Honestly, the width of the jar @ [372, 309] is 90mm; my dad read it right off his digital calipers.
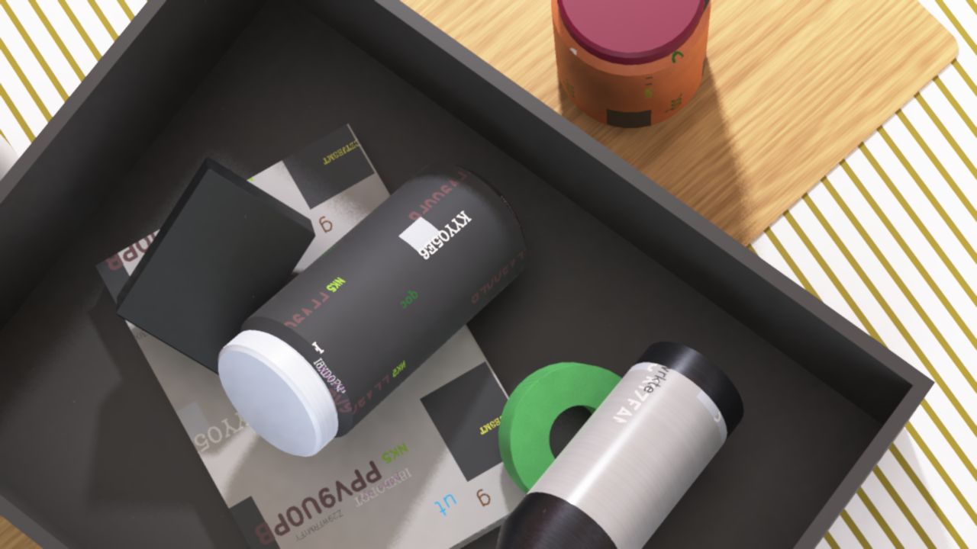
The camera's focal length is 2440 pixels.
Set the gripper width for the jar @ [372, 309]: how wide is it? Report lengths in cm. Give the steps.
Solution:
Actual size ~ 9.0 cm (from the question)
Answer: 9.0 cm
